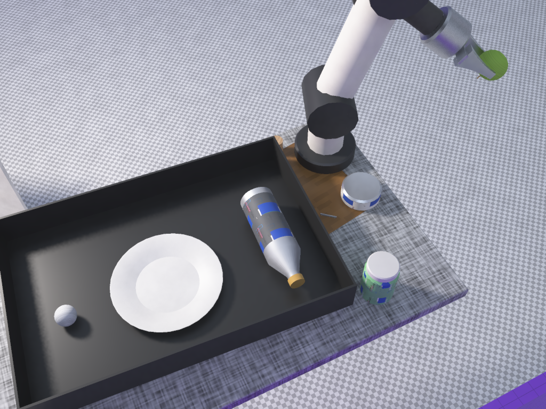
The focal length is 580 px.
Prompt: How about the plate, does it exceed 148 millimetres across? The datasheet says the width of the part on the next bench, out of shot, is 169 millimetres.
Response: yes

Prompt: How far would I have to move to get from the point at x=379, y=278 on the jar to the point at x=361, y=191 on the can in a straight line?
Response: approx. 254 millimetres

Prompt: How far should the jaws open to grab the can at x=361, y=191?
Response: approx. 84 millimetres

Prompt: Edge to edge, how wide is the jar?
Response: approx. 61 millimetres

